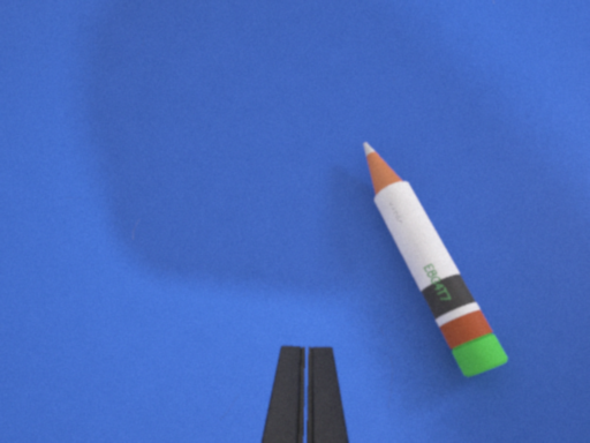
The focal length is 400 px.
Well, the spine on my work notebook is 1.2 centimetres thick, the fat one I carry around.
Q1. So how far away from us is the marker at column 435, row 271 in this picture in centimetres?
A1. ~15.2 centimetres

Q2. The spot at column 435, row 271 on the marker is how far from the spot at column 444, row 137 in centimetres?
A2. ~7.5 centimetres

